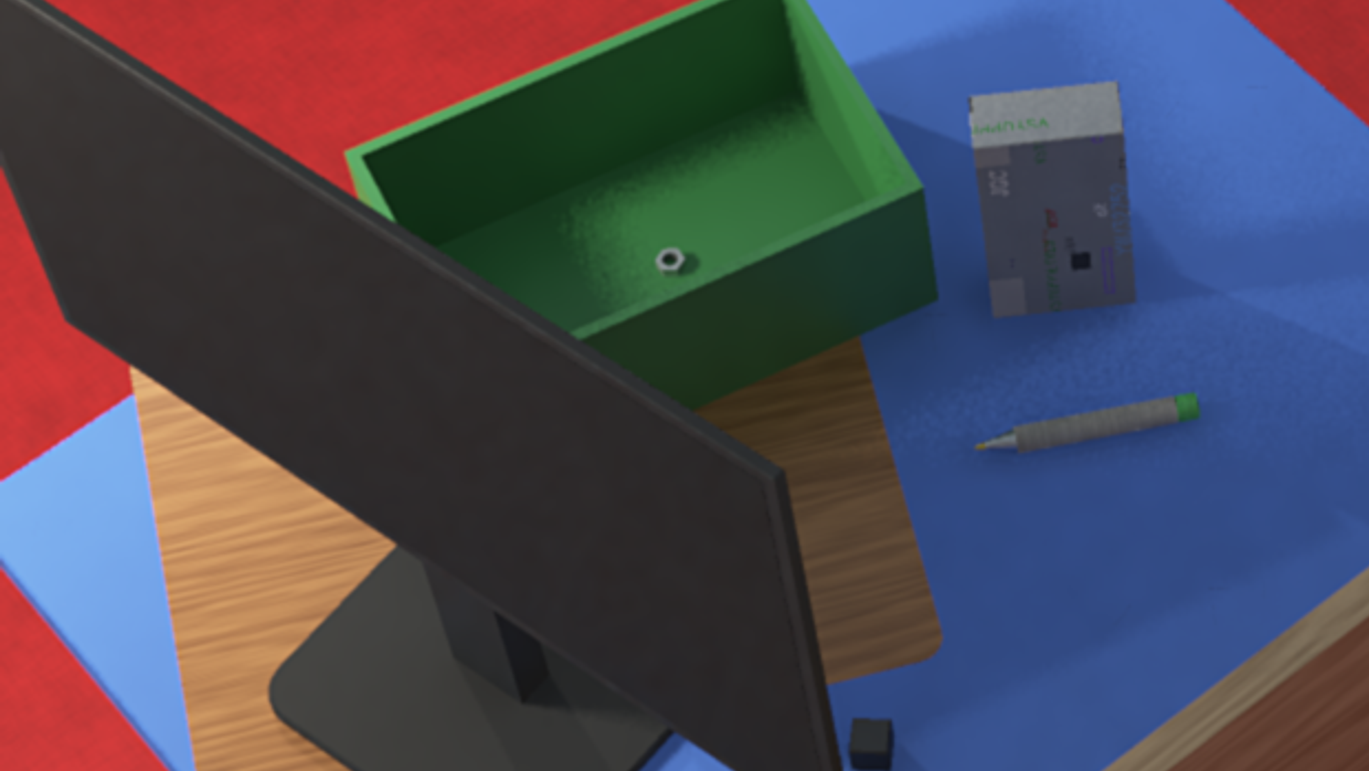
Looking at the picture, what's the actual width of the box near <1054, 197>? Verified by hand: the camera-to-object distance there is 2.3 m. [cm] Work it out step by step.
Depth ≈ 230.0 cm (as stated)
Opposite edges: (981, 207), (1126, 192)
Apparent size = √((1126 - 981)² + (207 - 192)²) = 146 px
Focal length ≈ 4510 px
True size = depth · apparent size / focal length = 230.0 · 146 / 4510 = 7.4 cm
